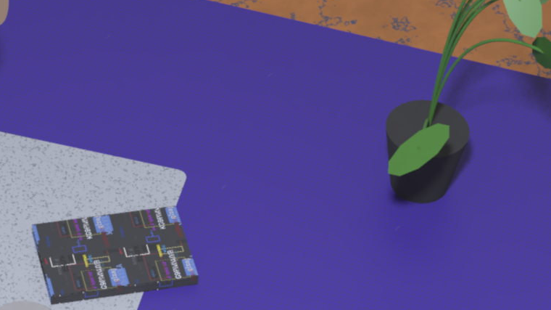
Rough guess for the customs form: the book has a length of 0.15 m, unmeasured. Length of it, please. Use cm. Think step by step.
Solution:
Distance from the camera: about 291.7 cm
Opposite edges: (41, 264), (187, 244)
Size in the image = sqrt((187 - 41)^2 + (264 - 244)^2) = 147 px
Focal length: about 2500 px
Real size = distance from the camera * size in the image / focal length = 291.7 * 147 / 2500 = 17.2 cm
